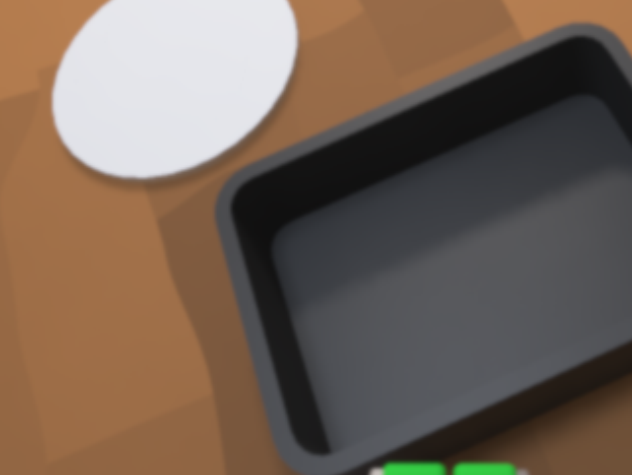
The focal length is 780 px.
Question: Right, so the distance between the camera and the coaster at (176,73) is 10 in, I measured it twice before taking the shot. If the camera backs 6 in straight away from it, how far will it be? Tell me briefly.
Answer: Going by the figure you gave, it's 16 in.

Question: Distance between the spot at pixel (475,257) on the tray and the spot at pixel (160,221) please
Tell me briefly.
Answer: 3.7 in

